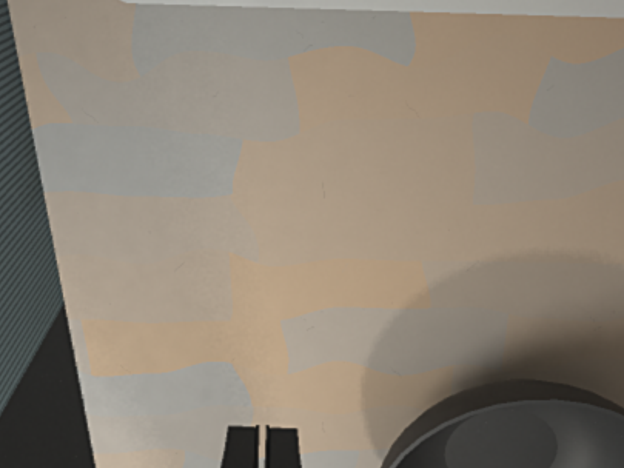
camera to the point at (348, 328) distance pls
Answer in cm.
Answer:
45.4
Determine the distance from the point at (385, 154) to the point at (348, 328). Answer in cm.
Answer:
12.3
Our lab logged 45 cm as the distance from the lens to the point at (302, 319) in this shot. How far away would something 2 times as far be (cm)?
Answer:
90
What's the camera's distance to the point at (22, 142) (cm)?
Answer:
75.6
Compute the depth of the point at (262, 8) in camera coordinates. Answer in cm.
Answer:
35.9
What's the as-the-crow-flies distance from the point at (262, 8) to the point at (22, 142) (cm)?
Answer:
50.2
